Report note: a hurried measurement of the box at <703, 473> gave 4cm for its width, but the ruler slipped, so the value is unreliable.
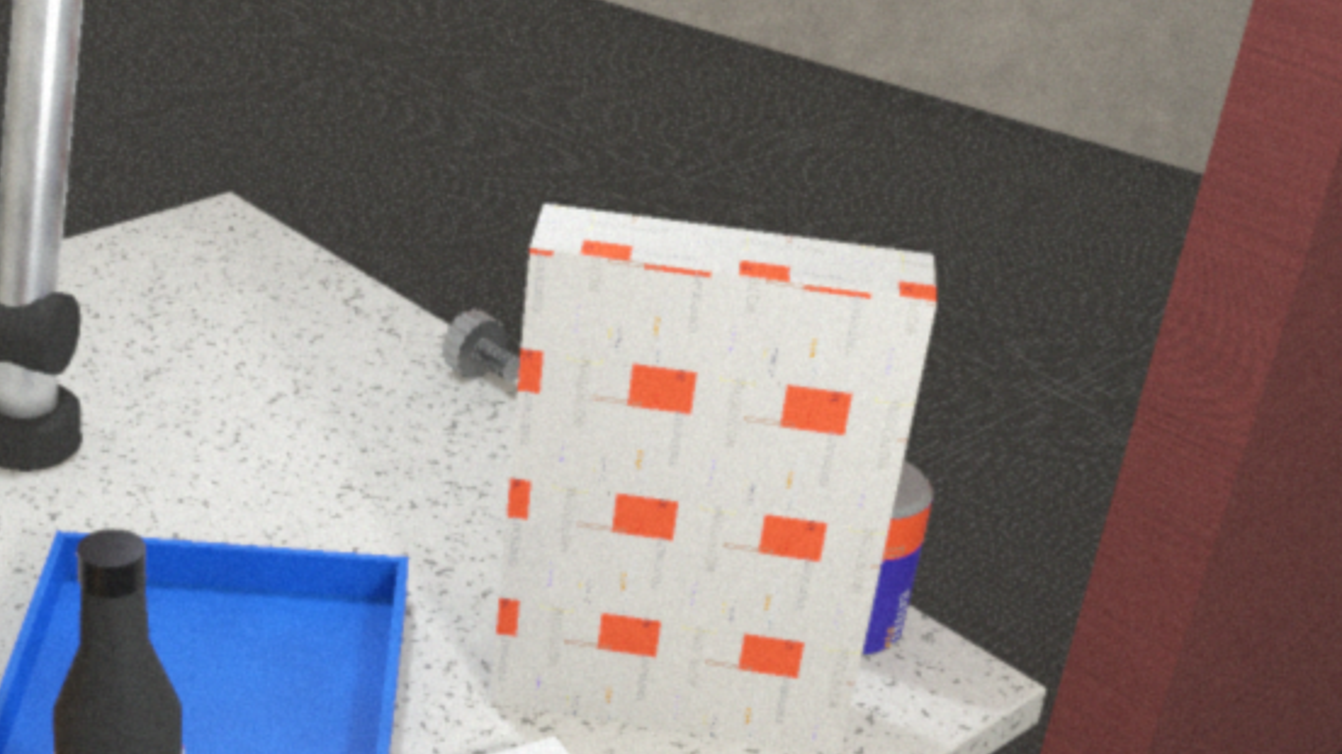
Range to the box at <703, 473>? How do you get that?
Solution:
Physical span: about 20.3 cm
Edge pixels: (513, 457), (892, 506)
Apparent span = sqrt((892 - 513)^2 + (506 - 457)^2) = 382 px
Focal length: about 2050 px
Depth = focal length * physical span / apparent span = 2050 * 20.3 / 382 = 108.9 cm
